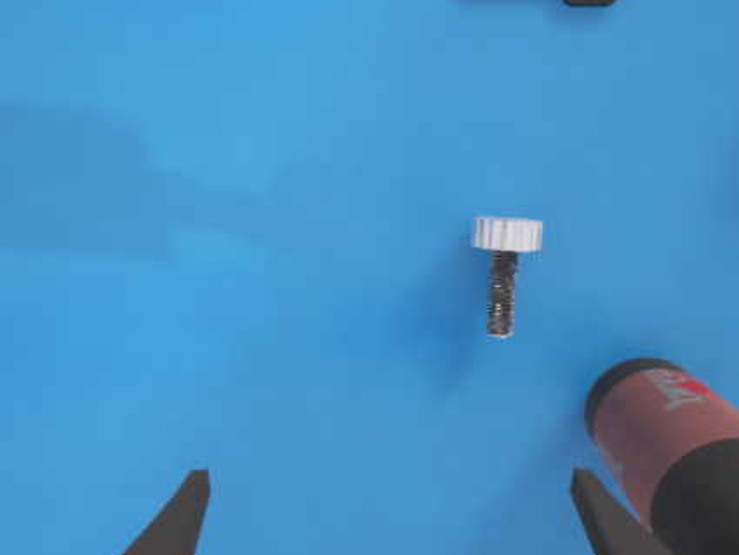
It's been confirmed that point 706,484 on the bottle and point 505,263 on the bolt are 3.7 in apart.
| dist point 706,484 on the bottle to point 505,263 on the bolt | 3.7 in |
